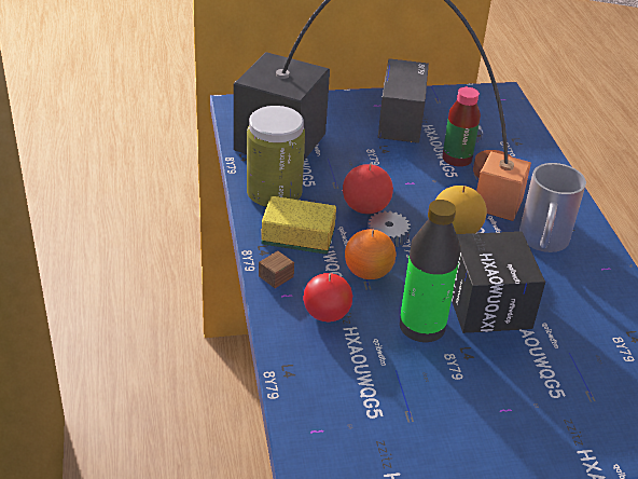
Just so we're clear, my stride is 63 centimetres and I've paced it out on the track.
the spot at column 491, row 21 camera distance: 353 centimetres
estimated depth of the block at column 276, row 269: 119.6 centimetres
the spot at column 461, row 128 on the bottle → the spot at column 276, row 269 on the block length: 38.7 centimetres
